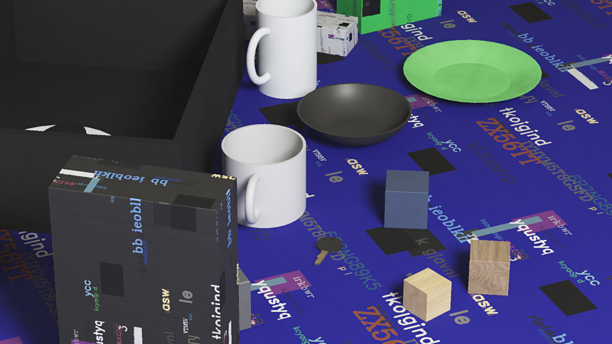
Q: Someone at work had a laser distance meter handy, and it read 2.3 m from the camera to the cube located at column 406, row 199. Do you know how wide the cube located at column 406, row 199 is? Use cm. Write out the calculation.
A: Distance ~ 230.0 cm (given)
Opposite edges: (385, 198), (427, 200)
Apparent size = sqrt((427 - 385)**2 + (200 - 198)**2) = 42 px
Focal length ~ 1850 px
True size = distance * apparent size / focal length = 230.0 * 42 / 1850 = 5.2 cm
